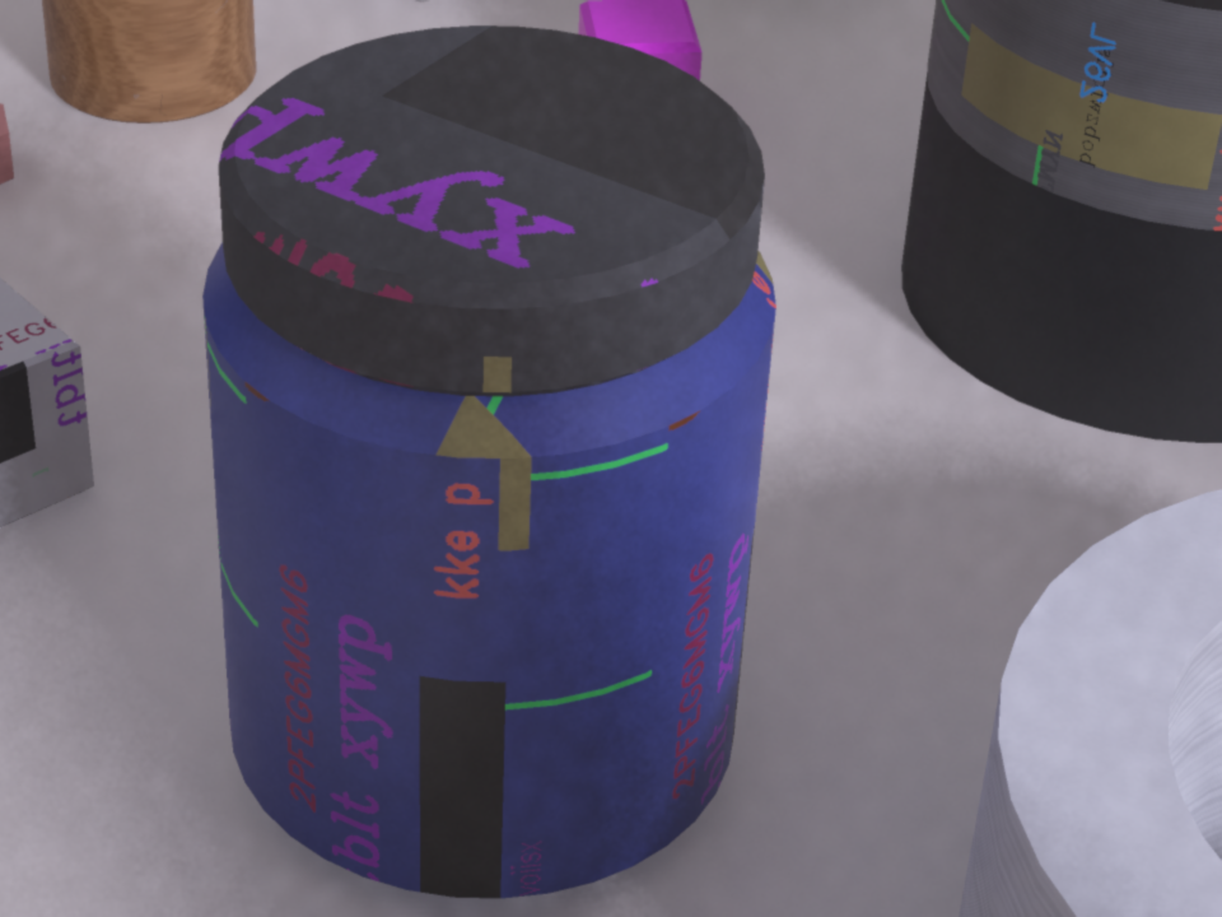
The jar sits 28 cm from the camera.
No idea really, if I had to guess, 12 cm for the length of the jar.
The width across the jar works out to 6.7 cm.
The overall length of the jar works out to 11 cm.
